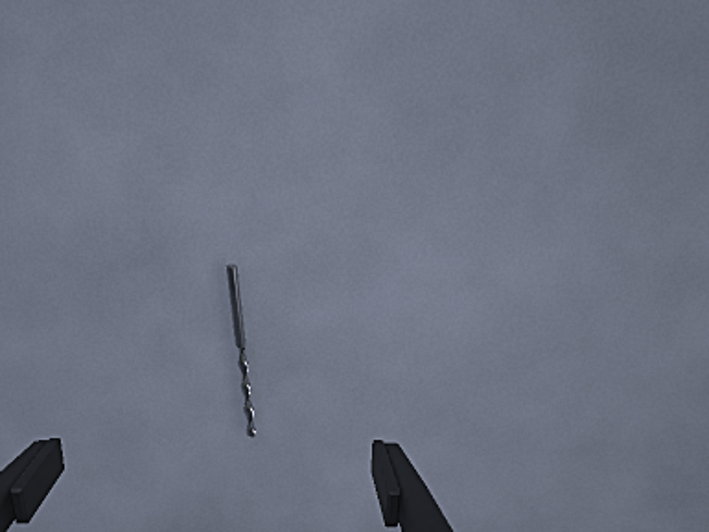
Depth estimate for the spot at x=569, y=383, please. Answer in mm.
About 170mm
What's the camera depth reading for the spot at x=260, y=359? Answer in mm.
About 157mm
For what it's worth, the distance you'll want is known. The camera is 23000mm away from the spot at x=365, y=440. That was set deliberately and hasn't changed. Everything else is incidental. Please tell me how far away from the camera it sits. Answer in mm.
Roughly 169mm. The 23000mm figure must have the wrong number or unit.
